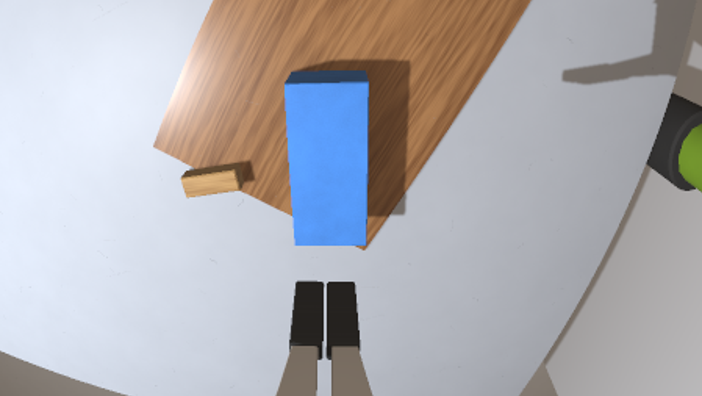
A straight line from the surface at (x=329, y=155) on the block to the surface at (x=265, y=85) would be 83 millimeters long.
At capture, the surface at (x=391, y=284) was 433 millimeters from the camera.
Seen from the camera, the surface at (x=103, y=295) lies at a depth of 442 millimeters.
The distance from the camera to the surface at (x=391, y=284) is 433 millimeters.
